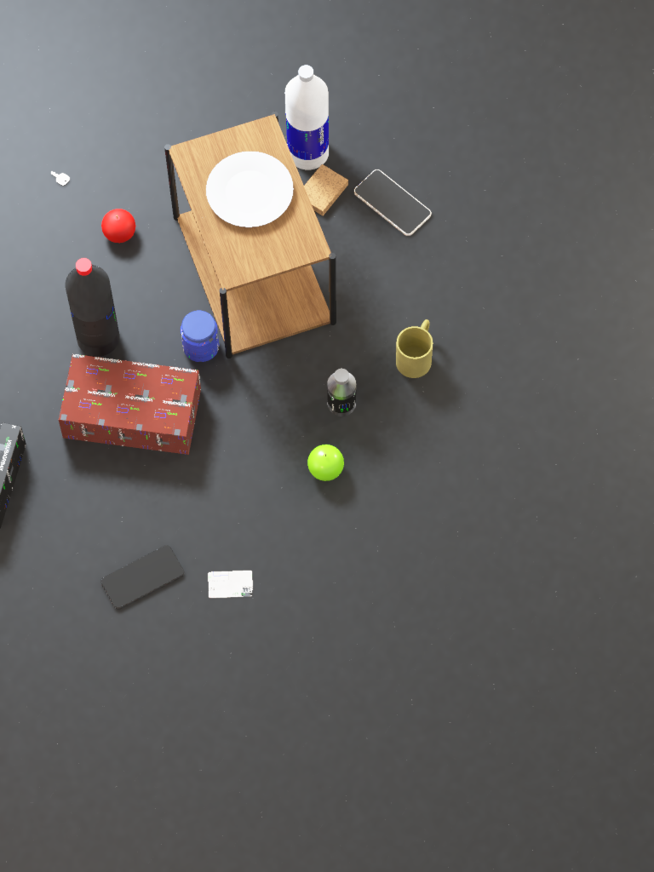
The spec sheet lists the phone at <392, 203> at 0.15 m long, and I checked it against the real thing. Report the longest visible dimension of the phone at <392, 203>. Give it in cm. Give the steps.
Actual size ≈ 15.0 cm (from the question)
Answer: 15.0 cm
